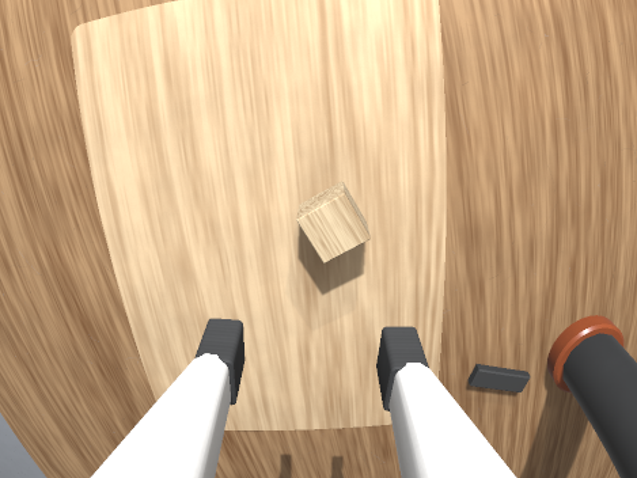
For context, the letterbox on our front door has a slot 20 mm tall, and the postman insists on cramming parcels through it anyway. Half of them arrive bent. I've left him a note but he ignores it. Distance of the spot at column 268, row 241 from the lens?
368 mm
